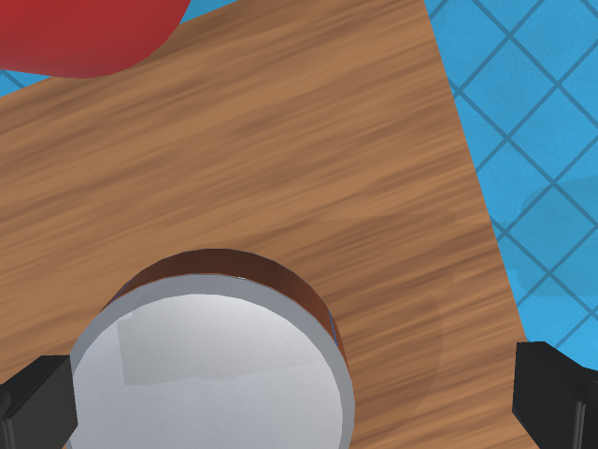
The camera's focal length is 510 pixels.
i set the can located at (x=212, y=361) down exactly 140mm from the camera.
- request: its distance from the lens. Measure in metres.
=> 0.14 meters.
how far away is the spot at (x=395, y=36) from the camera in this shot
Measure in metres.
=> Approximately 0.156 meters.
